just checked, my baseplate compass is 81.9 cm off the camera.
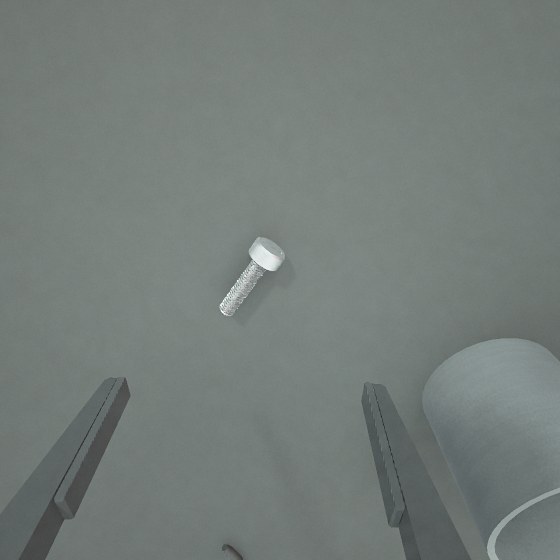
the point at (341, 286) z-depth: 17.8 cm
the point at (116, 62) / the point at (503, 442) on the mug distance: 21.4 cm
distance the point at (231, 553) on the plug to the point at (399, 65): 34.4 cm
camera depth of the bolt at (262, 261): 15.4 cm
